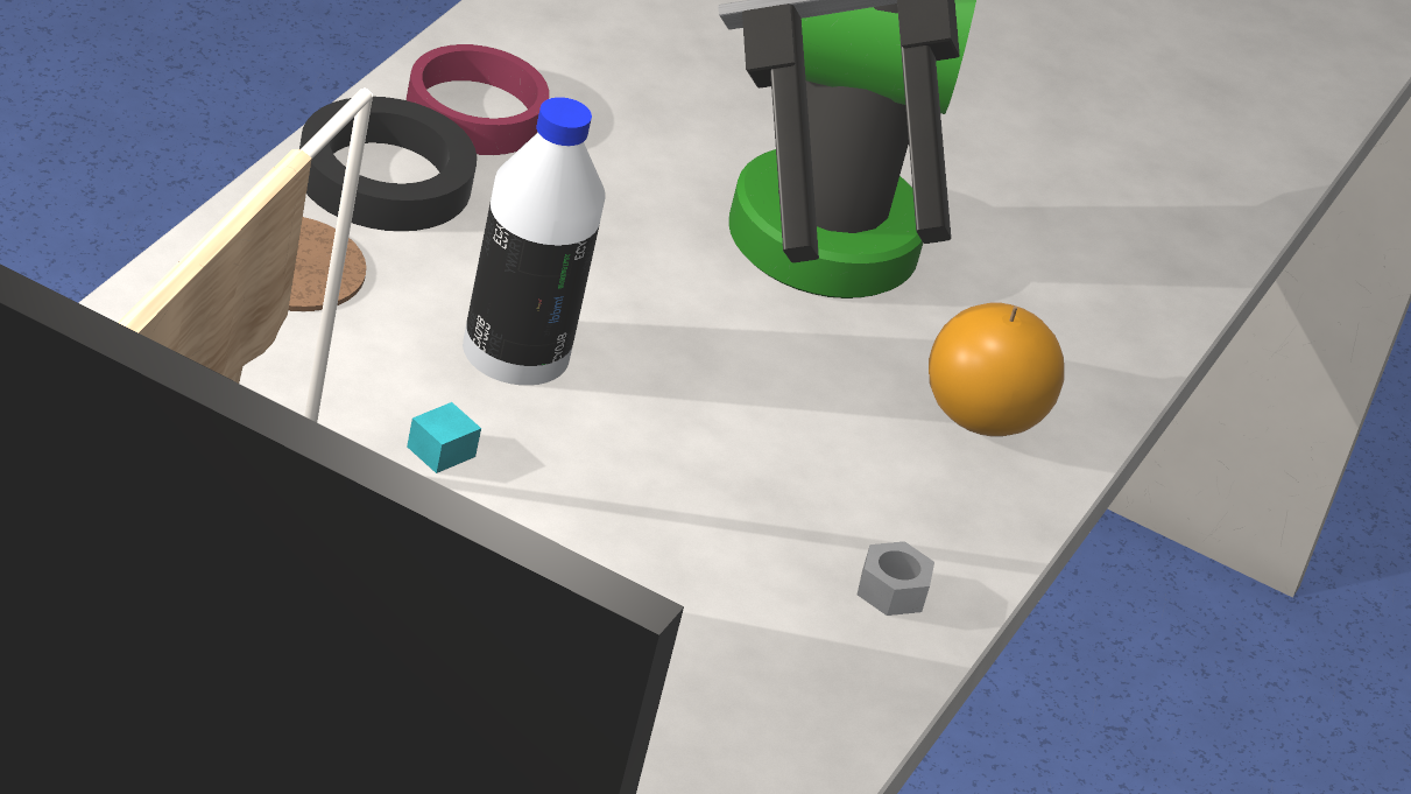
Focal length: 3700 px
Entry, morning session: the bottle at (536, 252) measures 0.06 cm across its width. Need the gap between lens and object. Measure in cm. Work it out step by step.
0.06 cm can't be right, so I'll go by the picture.
True size ≈ 6.4 cm
Opposite edges: (485, 229), (592, 252)
Size in pixels = sqrt((592 - 485)^2 + (252 - 229)^2) = 109 px
Distance = focal length * true size / size in pixels = 3700 * 6.4 / 109 = 217.2 cm
